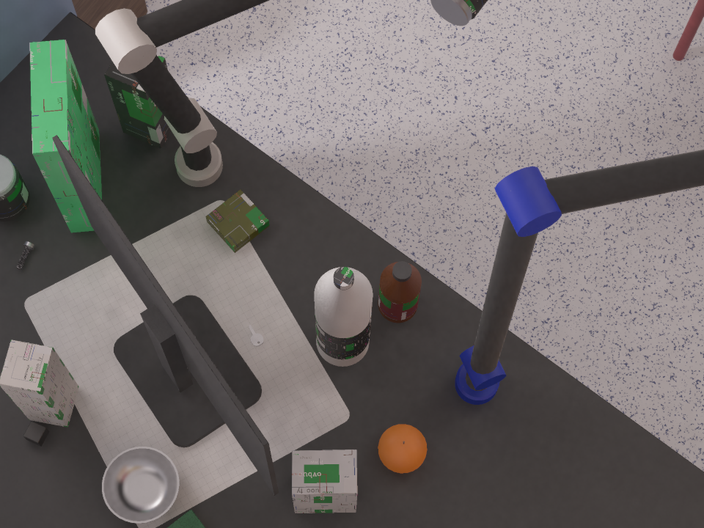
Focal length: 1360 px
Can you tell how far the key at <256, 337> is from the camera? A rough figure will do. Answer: around 2.2 metres
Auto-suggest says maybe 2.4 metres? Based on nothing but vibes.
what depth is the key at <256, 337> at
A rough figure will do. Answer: around 2.2 metres
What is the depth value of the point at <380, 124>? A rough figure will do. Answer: around 3.2 metres
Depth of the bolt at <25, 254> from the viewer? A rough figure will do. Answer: around 2.3 metres
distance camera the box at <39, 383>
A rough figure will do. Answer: around 2 metres
